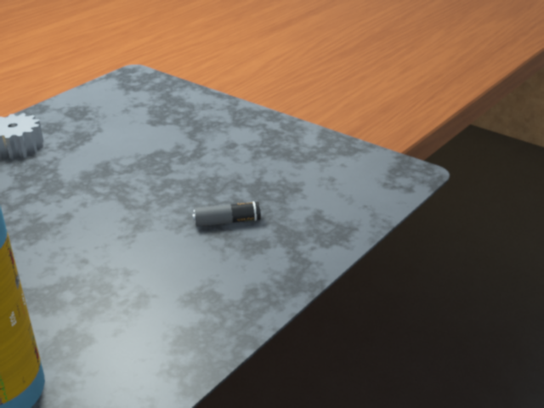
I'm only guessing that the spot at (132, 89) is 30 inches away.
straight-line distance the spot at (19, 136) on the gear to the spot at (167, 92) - 7 inches
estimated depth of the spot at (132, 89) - 31 inches
